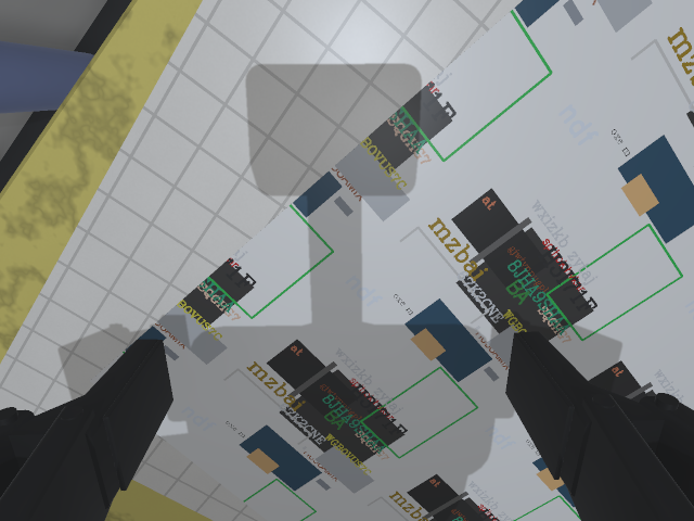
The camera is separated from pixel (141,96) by 5.4 inches.
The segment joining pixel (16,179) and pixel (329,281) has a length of 4.3 inches.
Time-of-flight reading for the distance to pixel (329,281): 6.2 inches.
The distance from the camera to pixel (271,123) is 5.5 inches.
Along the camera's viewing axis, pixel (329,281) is 6.2 inches out.
